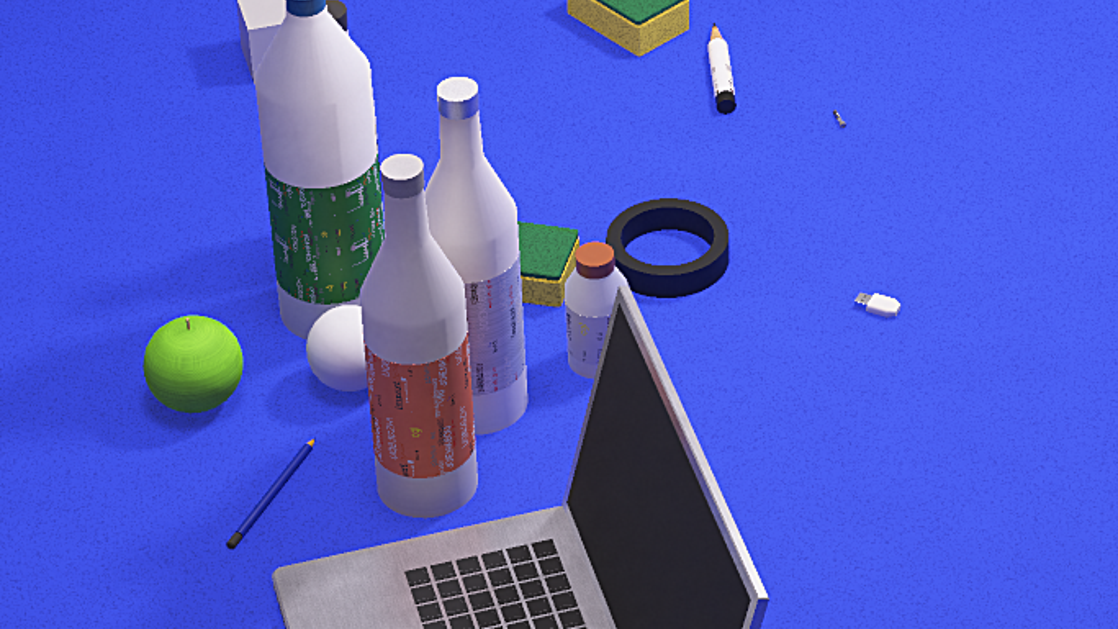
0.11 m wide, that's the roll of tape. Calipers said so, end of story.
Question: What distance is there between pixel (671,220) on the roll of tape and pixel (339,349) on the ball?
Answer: Approx. 0.39 m.

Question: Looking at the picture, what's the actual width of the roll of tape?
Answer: 0.11 m.

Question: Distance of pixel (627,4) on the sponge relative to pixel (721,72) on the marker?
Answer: Approx. 0.13 m.

